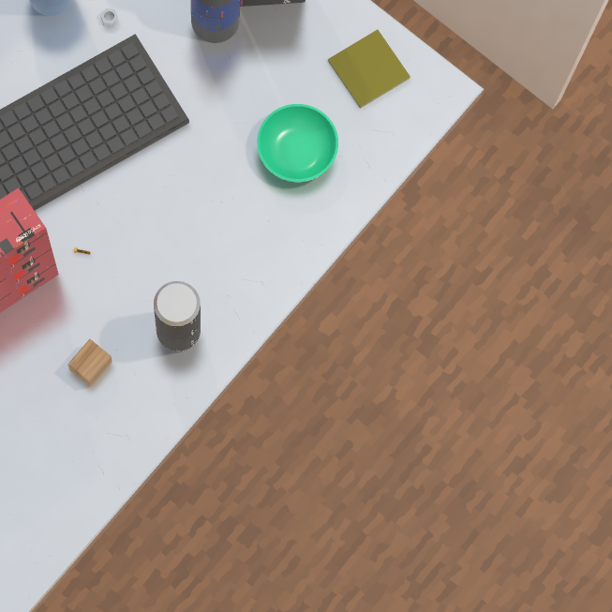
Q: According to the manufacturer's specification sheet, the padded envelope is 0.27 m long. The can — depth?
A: About 2.34 m from the camera.
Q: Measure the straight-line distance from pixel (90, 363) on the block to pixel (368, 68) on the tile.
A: About 0.5 m apart.
